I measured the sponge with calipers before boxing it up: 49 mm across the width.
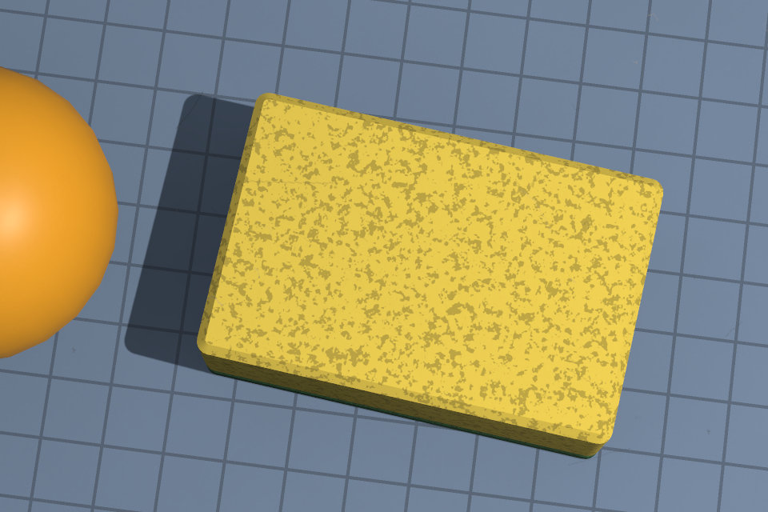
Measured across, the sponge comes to 49 mm.
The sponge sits 390 mm from the camera.
